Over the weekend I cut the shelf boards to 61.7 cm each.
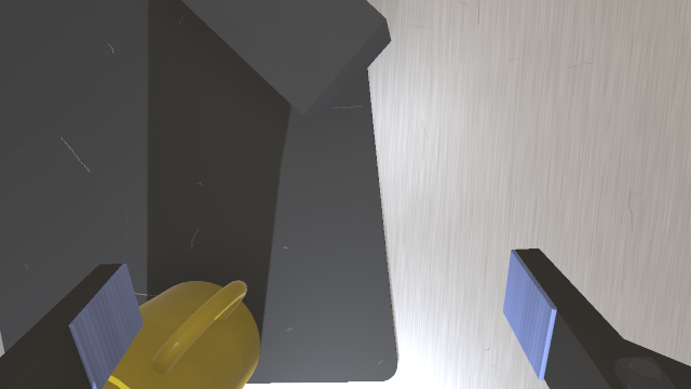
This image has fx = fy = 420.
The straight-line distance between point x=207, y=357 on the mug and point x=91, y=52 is 21.5 cm.
